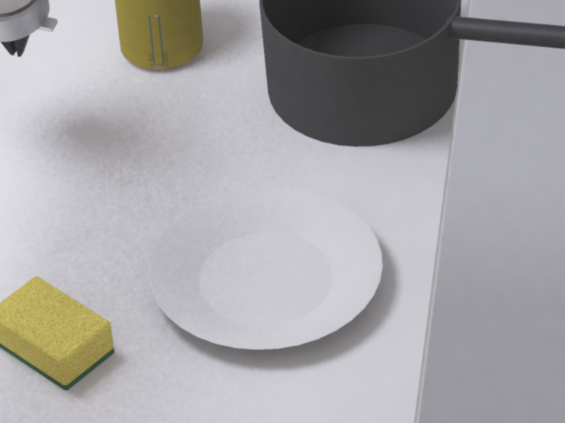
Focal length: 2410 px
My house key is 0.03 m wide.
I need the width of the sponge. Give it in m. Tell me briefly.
Just about 0.07 m.
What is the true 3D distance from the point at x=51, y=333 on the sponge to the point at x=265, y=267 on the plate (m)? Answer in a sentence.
I'd say 0.23 m.
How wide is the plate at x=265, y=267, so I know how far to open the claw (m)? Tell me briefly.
Probably around 0.22 m.
